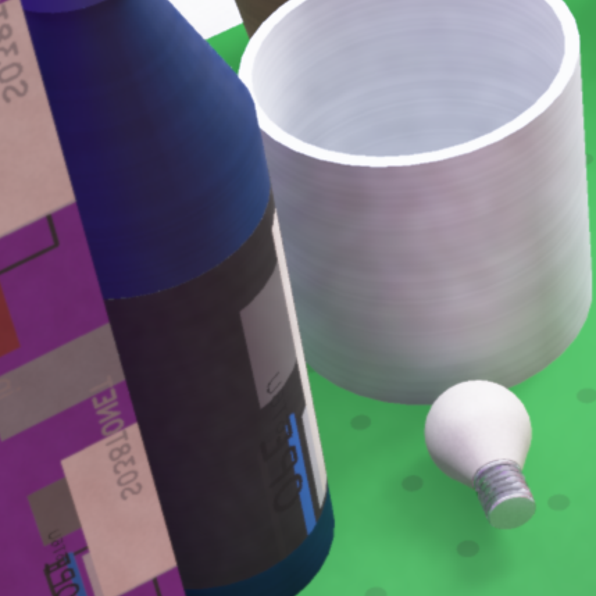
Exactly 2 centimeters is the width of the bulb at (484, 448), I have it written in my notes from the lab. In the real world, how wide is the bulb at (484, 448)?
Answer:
2 centimeters.
